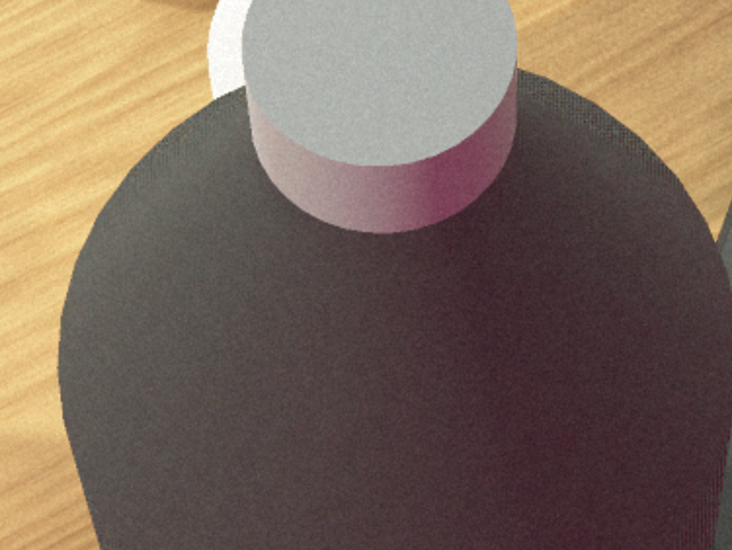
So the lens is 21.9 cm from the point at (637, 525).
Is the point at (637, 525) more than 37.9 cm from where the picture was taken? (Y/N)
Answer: N
